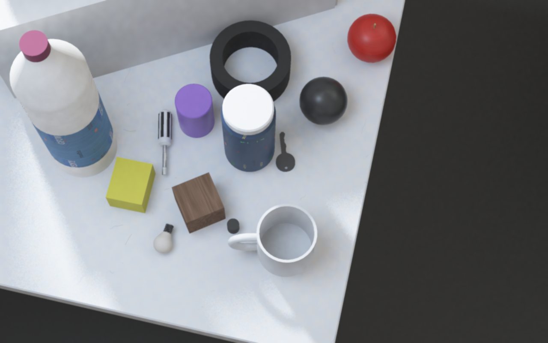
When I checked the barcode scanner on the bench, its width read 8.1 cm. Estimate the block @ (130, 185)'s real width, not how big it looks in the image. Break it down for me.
Distance from the camera ≈ 125.4 cm
Endpoints: (110, 179), (151, 190)
Apparent size = √((151 - 110)² + (190 - 179)²) = 42 px
Focal length ≈ 960 px
True size = distance from the camera × apparent size / focal length = 125.4 × 42 / 960 = 5.5 cm
